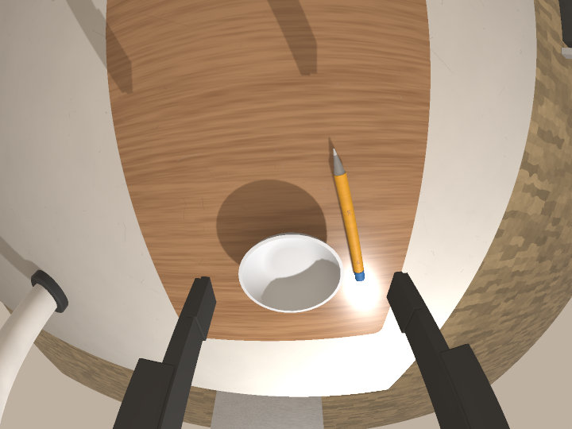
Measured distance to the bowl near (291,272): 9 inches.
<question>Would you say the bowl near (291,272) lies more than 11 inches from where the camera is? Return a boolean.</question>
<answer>false</answer>
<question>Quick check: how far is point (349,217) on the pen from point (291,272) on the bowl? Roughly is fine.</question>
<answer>It comes to 3 inches.</answer>
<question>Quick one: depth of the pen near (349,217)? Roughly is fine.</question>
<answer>8 inches from the camera.</answer>
